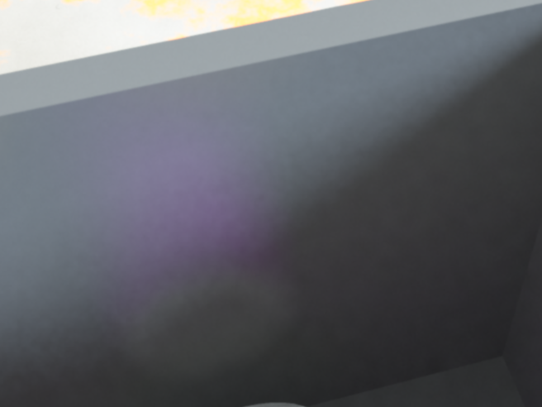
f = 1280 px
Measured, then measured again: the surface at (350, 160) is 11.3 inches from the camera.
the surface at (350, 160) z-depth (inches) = 11.3
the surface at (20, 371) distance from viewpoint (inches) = 12.5
